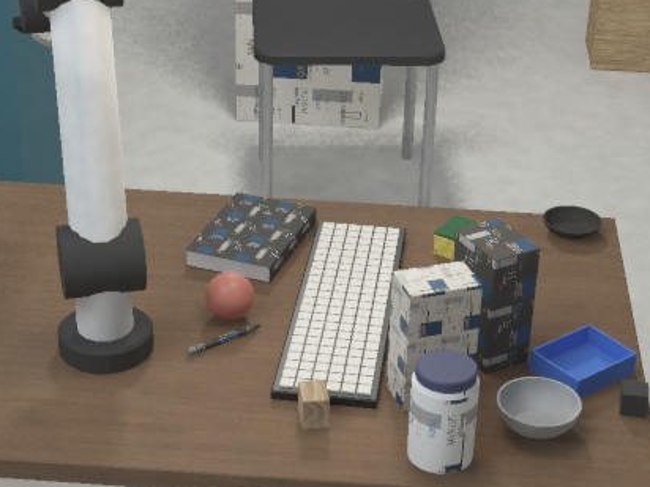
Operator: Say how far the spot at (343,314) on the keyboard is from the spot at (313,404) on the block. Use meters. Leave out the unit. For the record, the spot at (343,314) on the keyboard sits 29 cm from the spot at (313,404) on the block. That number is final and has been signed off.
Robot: 0.29
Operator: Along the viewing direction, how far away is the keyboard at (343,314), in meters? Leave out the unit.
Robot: 2.4
